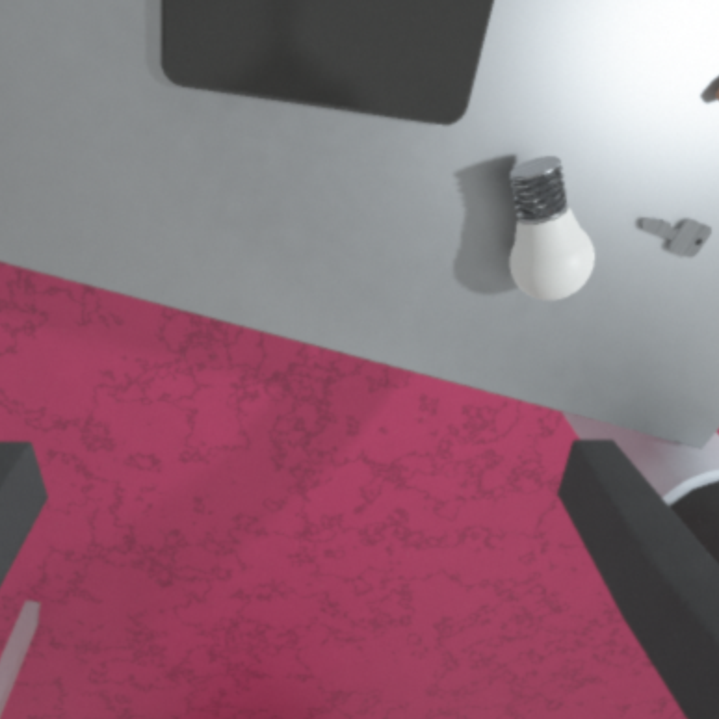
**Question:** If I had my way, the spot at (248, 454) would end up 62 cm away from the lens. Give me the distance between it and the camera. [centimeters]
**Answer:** Roughly 118 cm

